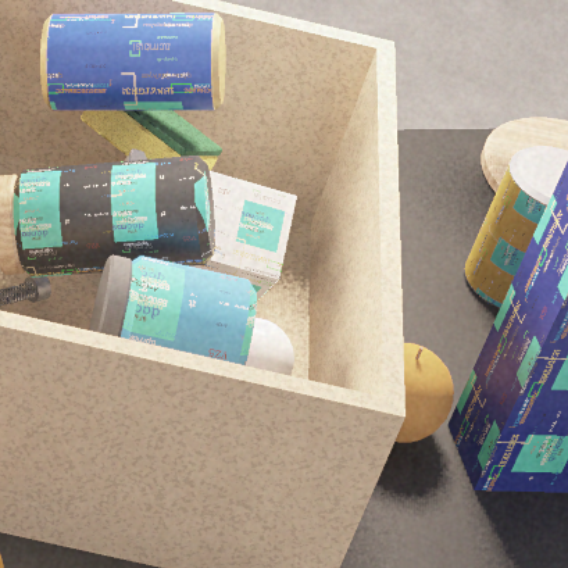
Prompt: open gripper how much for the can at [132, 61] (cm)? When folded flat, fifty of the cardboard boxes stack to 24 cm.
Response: about 6 cm

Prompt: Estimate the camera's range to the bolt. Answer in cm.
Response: about 170 cm

